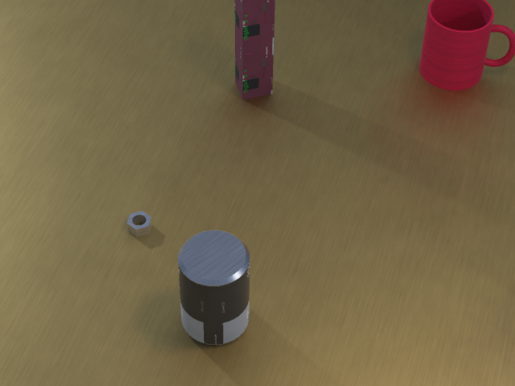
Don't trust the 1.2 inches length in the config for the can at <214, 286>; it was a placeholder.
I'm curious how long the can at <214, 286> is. 4.9 inches.
